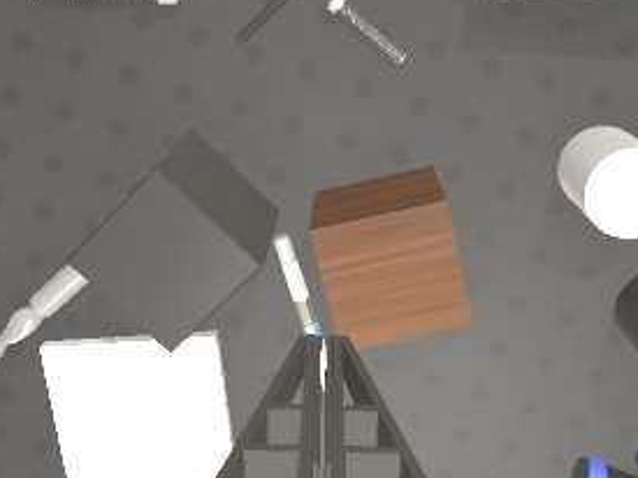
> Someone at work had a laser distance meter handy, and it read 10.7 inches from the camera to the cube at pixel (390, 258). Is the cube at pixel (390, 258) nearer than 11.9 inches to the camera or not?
yep
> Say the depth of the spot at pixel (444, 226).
10.5 inches from the camera.
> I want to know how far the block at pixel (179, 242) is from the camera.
10.1 inches from the camera.
